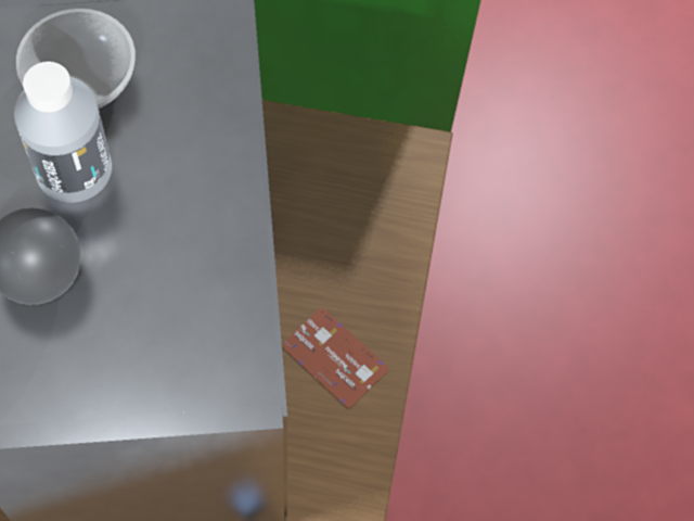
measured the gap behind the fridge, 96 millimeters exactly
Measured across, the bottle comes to 53 millimeters.
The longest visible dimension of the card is 86 millimeters.
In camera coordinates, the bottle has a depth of 864 millimeters.
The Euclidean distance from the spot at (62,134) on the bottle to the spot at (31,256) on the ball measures 83 millimeters.
